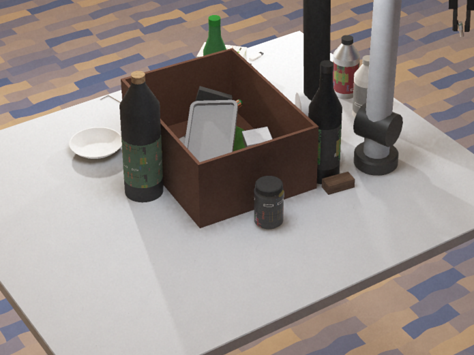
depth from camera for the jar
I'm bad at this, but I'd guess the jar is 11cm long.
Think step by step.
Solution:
Real size ~ 11.7 cm
Opposite edges: (268, 176), (268, 229)
Size in pixels = 229 - 176 = 53 px
Focal length ~ 1260 px
Depth = focal length * real size / size in pixels = 1260 * 11.7 / 53 = 278.2 cm
